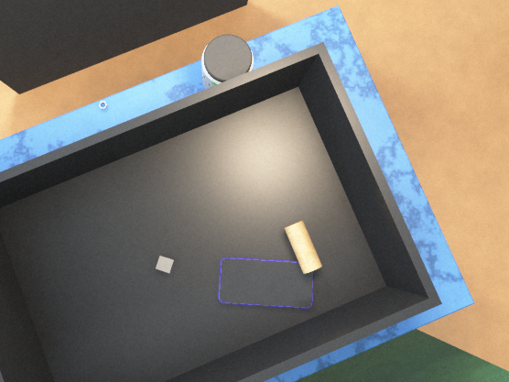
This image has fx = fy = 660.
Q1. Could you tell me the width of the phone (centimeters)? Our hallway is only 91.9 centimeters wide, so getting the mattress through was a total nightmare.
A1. 7.5 cm

